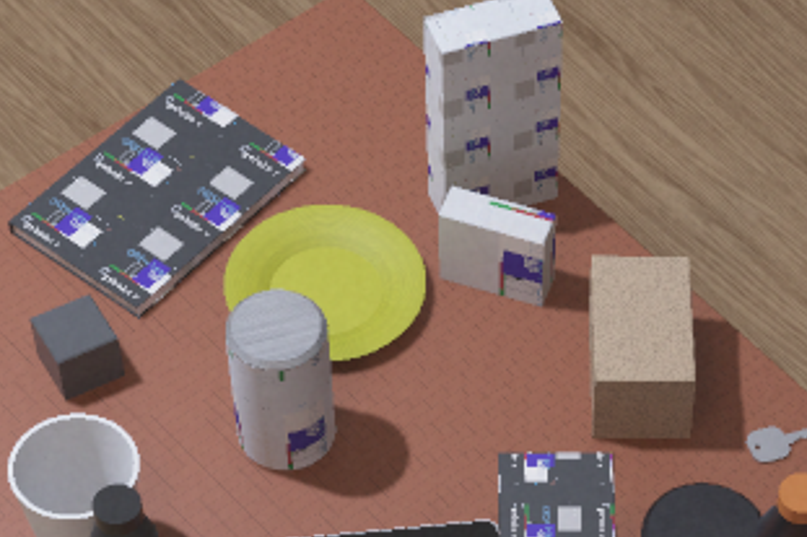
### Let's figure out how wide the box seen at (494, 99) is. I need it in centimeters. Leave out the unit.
10

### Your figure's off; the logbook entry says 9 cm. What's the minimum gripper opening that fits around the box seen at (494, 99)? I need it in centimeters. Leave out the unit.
9

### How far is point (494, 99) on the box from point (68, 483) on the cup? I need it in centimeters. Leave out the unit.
37

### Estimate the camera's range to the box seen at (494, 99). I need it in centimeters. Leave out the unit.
186

